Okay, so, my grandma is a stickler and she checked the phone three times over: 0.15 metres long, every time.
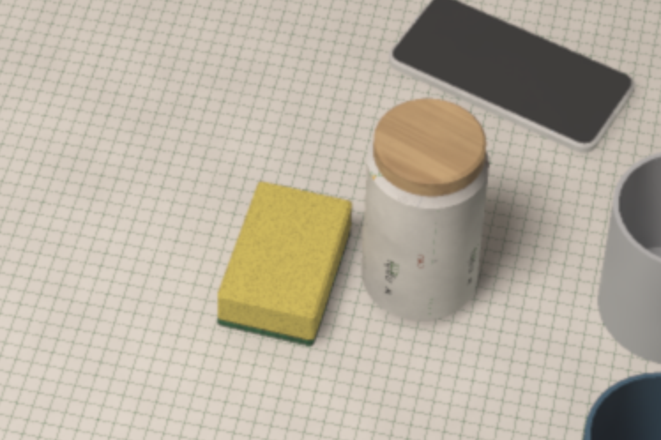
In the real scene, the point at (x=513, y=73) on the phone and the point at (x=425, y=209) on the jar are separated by 0.23 metres, point to point.
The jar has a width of 0.07 metres.
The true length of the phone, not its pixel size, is 0.15 metres.
